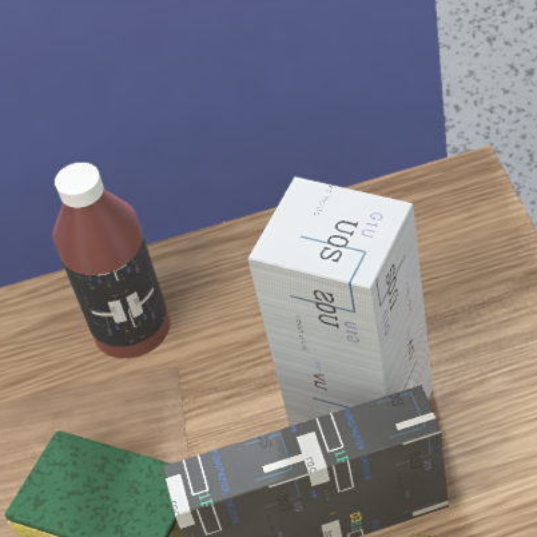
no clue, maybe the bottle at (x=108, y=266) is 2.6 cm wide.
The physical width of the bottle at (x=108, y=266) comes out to 5.8 cm.
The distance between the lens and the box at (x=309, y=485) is 89.4 cm.
